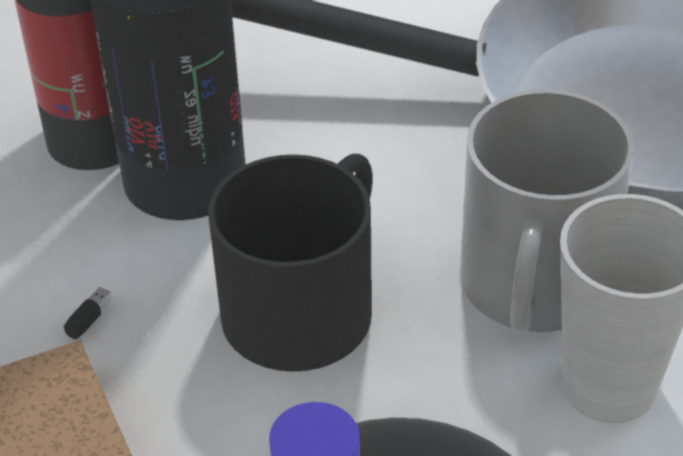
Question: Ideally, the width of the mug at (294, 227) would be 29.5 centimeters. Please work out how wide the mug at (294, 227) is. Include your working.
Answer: Depth ≈ 79.2 cm
Endpoints: (214, 262), (371, 262)
Size in pixels = 371 − 214 = 157 px
Focal length ≈ 1500 px
True size = depth × size in pixels / focal length = 79.2 × 157 / 1500 = 8.3 cm
